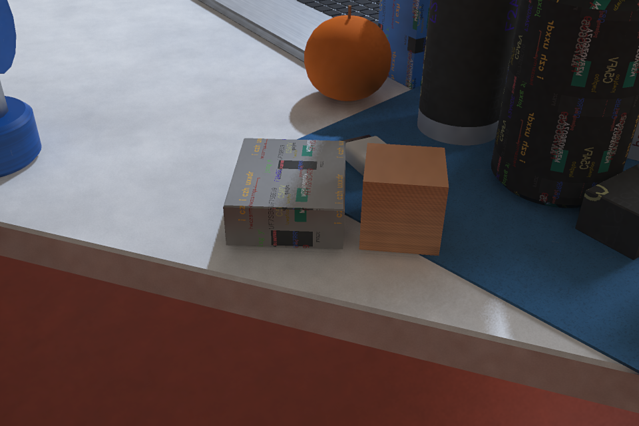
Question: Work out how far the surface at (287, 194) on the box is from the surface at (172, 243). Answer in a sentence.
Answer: The direct distance between the surface at (287, 194) on the box and the surface at (172, 243) works out to 7.4 cm.

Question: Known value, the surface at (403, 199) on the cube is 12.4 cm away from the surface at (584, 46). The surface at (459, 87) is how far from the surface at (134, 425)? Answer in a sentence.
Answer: Taking depth into account, the surface at (134, 425) and the surface at (459, 87) are 78.1 cm apart.

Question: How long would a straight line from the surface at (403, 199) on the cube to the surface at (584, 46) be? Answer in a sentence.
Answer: In the real scene, the surface at (403, 199) on the cube and the surface at (584, 46) are separated by 12.4 cm, point to point.

